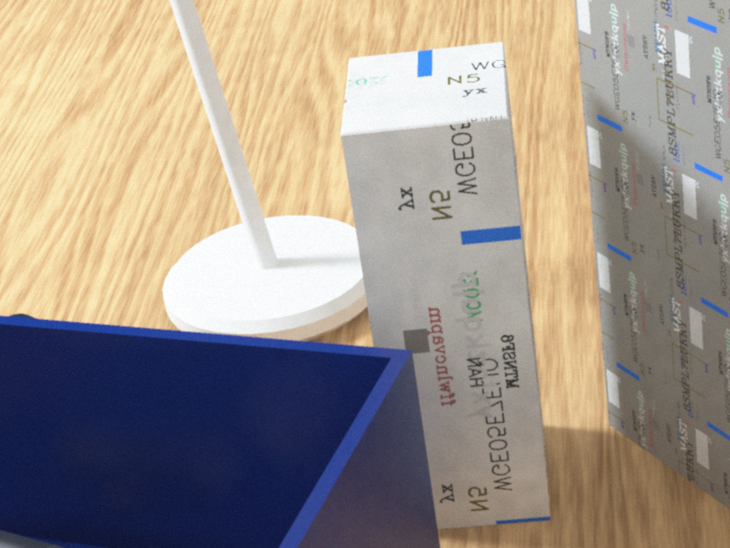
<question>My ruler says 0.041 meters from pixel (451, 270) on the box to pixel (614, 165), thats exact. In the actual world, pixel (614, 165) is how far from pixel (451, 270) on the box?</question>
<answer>0.041 meters</answer>
